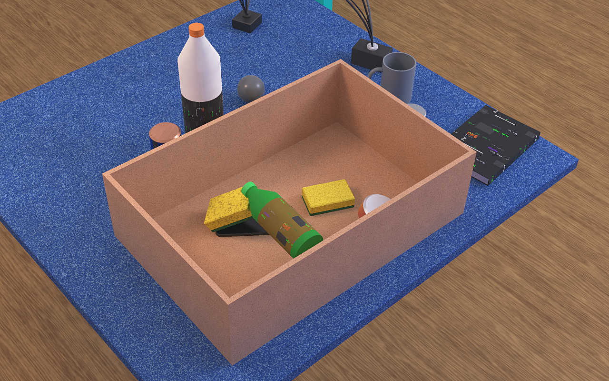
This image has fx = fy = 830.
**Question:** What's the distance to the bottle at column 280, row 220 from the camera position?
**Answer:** 5 ft.

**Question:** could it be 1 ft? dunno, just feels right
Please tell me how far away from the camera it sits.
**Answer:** 5 ft.

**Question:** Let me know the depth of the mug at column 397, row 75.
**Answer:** 6 ft.

